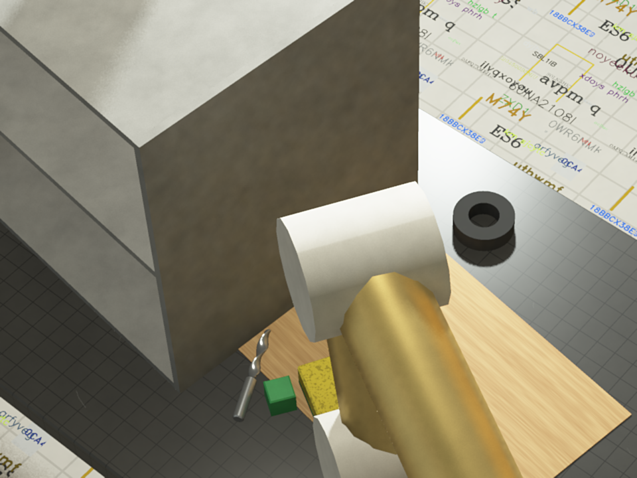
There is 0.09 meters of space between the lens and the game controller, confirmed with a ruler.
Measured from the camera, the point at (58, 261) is 1.98 meters away.
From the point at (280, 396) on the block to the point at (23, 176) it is 0.4 meters.
